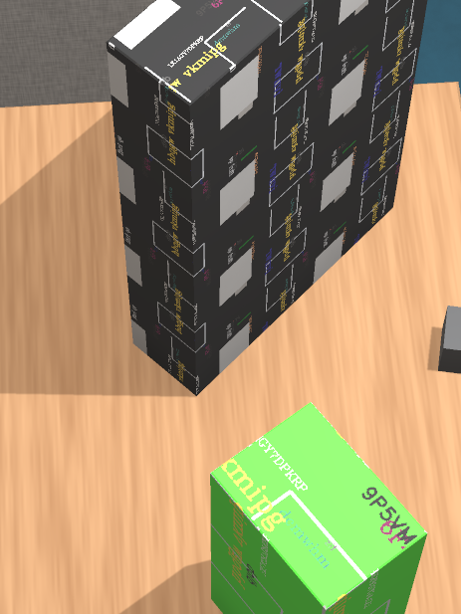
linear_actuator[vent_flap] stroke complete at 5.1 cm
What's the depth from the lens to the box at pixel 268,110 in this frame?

88.4 cm

